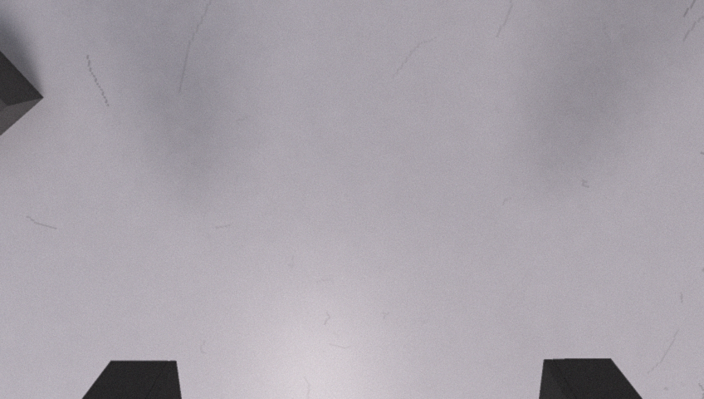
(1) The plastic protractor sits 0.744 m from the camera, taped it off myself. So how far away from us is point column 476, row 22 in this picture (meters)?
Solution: 0.145 m
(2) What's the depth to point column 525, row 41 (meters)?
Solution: 0.146 m
